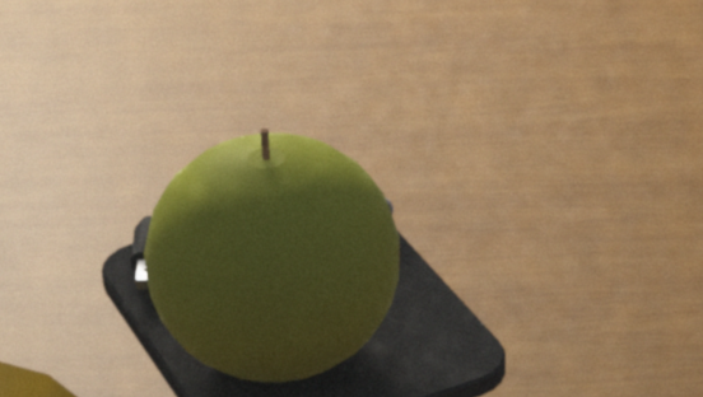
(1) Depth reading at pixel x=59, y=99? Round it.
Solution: 1.24 m
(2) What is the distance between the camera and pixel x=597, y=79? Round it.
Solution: 1.24 m
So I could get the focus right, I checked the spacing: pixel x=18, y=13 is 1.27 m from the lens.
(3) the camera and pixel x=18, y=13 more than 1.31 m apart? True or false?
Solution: false
